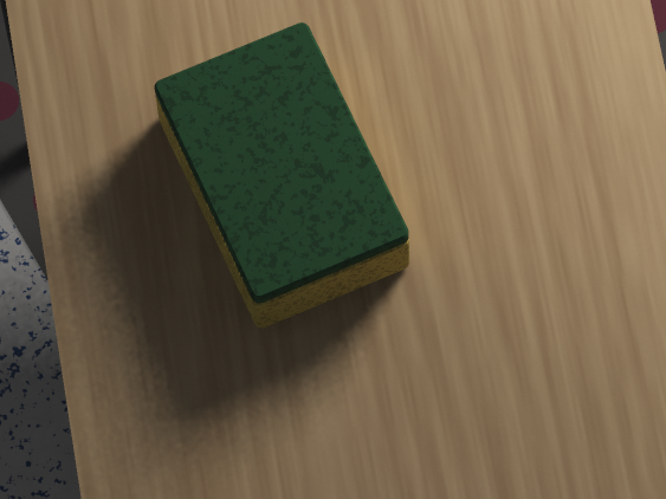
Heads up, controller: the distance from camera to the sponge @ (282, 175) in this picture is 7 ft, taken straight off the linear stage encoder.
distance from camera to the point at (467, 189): 7 ft
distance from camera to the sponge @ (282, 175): 7 ft
